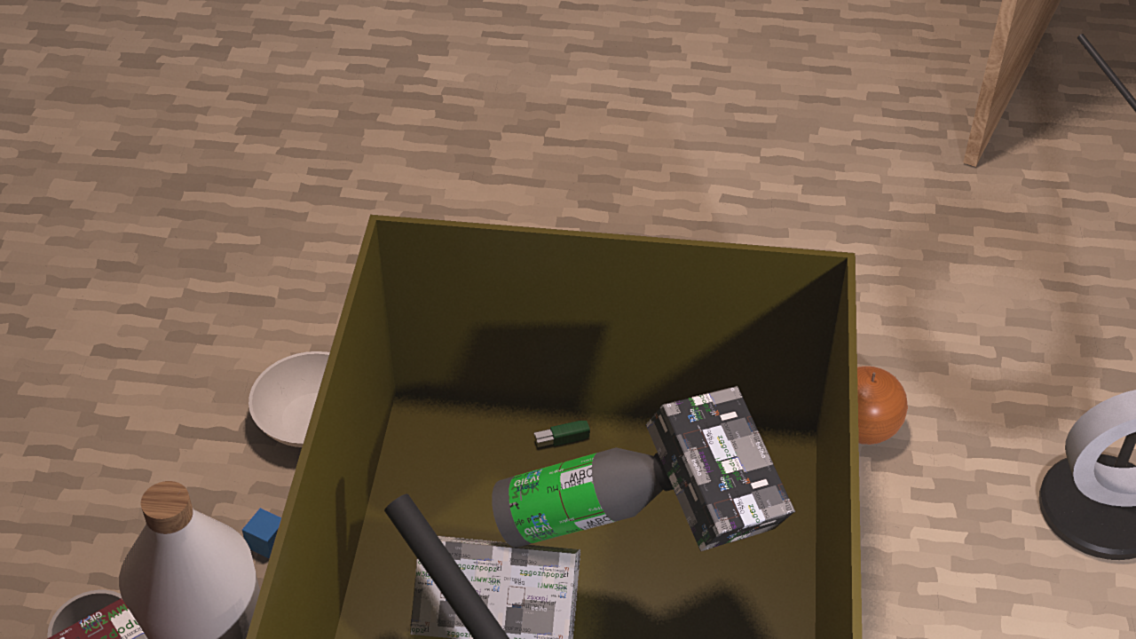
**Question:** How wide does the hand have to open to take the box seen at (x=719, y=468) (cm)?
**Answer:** 7.4 cm.

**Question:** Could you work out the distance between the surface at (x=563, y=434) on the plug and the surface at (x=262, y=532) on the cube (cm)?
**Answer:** 27.7 cm.

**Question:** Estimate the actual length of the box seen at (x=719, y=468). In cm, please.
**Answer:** 11 cm.

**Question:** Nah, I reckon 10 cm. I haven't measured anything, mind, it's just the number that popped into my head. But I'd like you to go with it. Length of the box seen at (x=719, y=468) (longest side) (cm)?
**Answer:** 11 cm.

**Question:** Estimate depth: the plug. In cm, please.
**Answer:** 142.2 cm.

